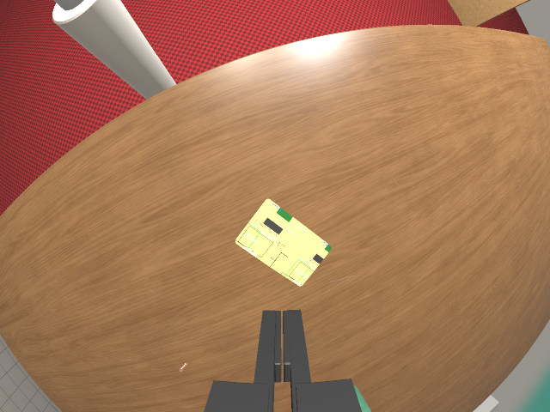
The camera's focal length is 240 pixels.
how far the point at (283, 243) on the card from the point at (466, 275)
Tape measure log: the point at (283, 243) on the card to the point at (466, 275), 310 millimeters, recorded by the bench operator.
310 millimeters
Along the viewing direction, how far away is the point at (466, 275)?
284 millimeters
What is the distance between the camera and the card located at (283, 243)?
233 millimeters
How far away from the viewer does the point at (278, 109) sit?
218 millimeters
